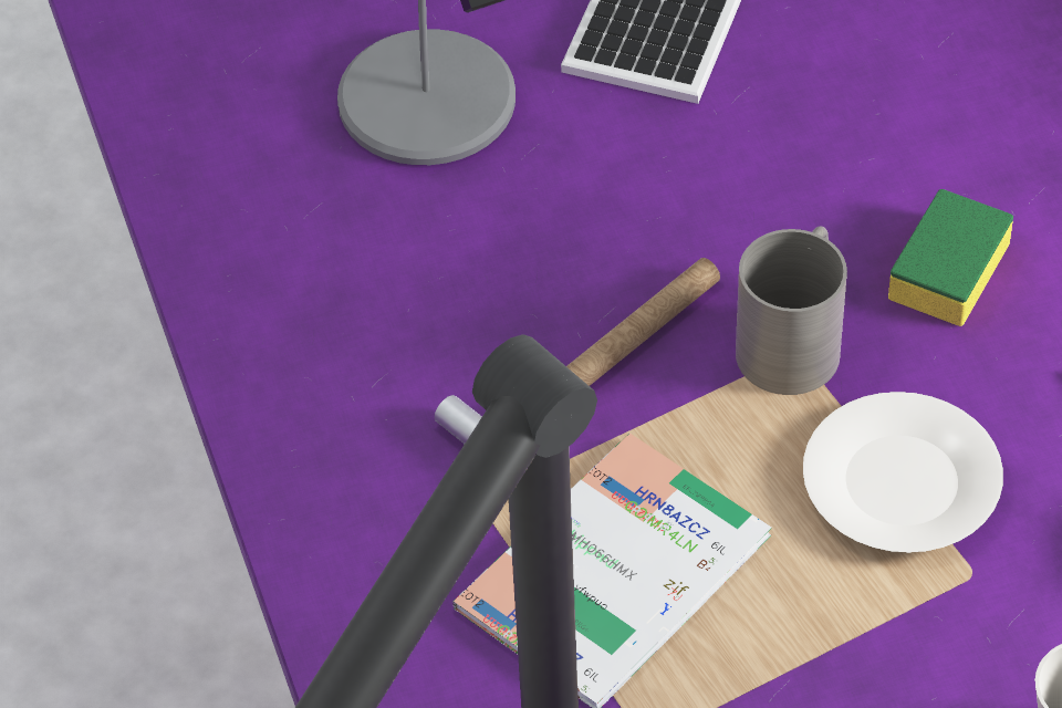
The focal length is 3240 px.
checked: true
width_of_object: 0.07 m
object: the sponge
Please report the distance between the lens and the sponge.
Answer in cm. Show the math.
Actual size ~ 7.0 cm (from the question)
Edge pixels: (912, 235), (988, 278)
Apparent size = sqrt((988 - 912)**2 + (278 - 235)**2) = 87 px
Depth = focal length * actual size / apparent size = 3240 * 7.0 / 87 = 260.7 cm
